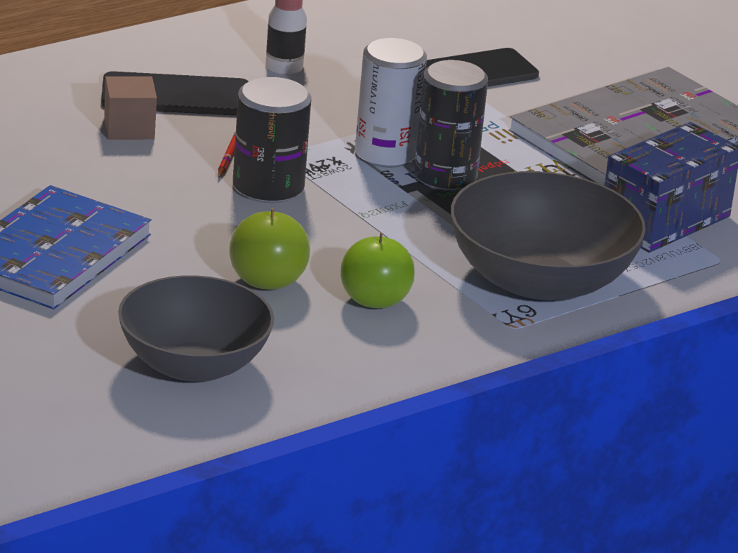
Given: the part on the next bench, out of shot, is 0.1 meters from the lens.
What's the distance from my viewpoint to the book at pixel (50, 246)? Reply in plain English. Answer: Maybe 2.9 meters.
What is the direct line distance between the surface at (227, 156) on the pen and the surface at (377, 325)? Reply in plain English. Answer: roughly 0.3 meters
